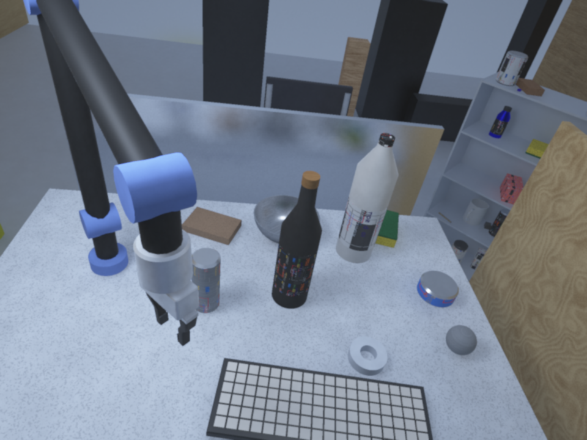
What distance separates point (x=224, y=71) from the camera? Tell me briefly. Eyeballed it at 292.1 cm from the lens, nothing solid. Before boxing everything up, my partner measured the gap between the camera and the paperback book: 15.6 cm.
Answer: Looks like 297.4 cm.
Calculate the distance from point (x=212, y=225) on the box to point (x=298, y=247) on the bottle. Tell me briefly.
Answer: Somewhere around 31.7 cm.
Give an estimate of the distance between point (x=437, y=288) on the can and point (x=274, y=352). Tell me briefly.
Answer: Just about 38.5 cm.
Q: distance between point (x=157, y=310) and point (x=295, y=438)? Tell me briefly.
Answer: About 30.1 cm apart.
